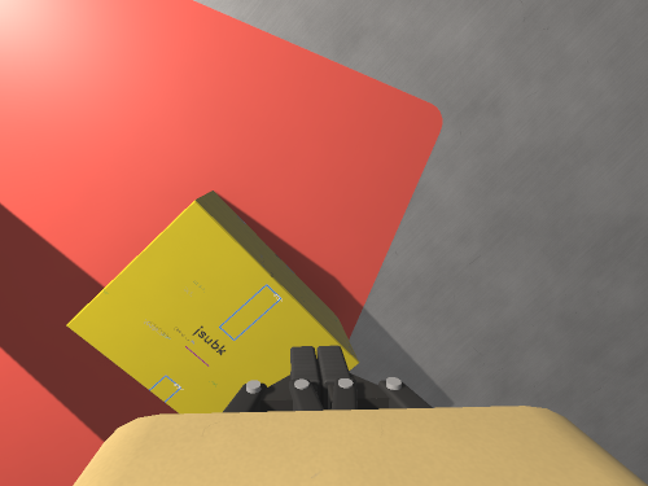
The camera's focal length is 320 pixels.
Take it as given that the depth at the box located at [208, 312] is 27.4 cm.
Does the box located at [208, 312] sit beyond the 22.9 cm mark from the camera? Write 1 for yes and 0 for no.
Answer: 1
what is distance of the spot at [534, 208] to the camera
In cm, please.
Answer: approximately 41.7 cm
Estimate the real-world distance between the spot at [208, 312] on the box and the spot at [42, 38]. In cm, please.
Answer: approximately 30.5 cm
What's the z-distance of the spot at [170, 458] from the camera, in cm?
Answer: approximately 6.9 cm
